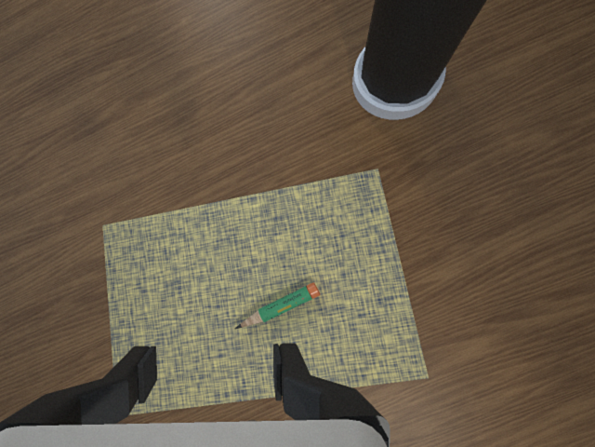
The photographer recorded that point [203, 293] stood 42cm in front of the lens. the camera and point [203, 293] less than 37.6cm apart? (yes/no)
no
